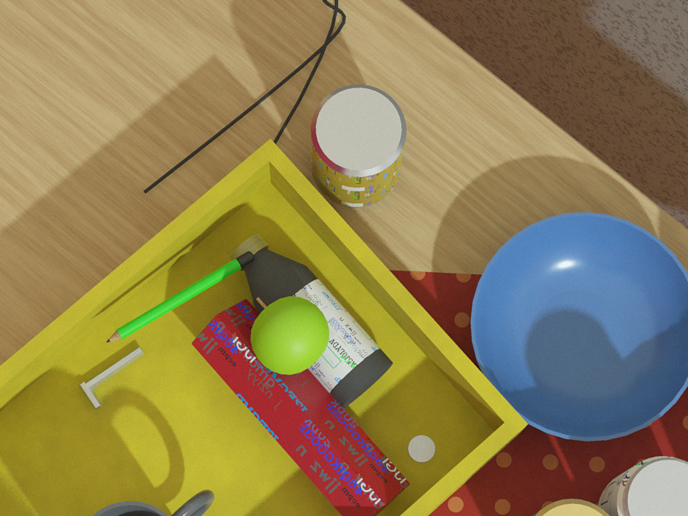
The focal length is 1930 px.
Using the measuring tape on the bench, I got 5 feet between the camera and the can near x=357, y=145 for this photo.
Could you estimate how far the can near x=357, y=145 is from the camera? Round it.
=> 5 feet
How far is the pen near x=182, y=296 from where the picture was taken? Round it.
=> 5 feet
